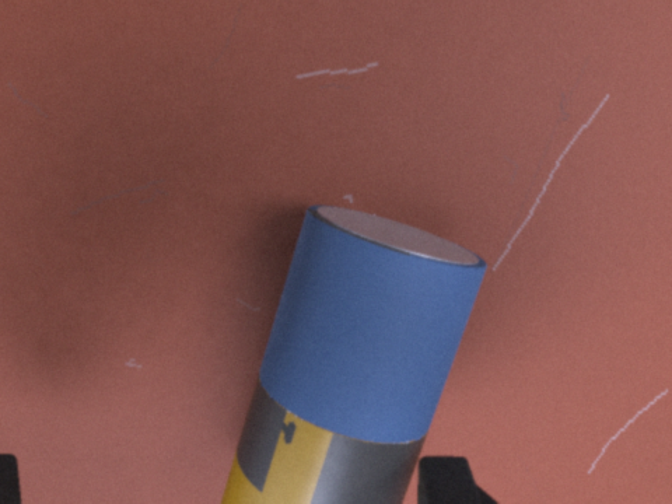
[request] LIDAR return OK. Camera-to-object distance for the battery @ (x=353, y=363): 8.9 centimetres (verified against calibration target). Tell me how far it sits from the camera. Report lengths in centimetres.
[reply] The depth is 8.9 centimetres.
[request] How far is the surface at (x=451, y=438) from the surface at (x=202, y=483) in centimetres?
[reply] 4.6 centimetres
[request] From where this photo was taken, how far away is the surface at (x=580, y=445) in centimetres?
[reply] Depth: 12.3 centimetres.
